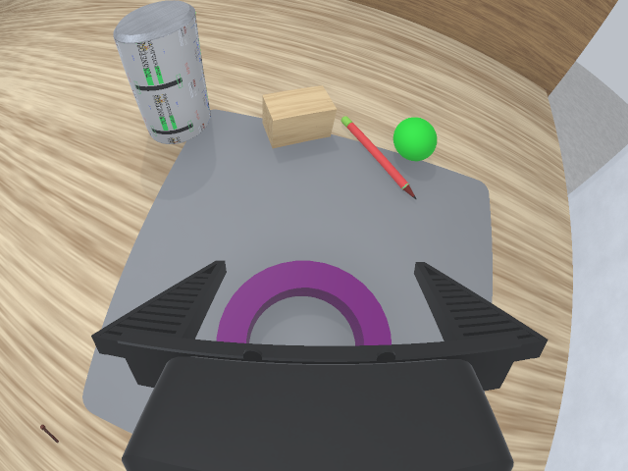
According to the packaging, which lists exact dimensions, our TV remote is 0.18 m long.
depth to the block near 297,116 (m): 0.256
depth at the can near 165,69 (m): 0.196
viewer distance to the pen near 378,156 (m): 0.286
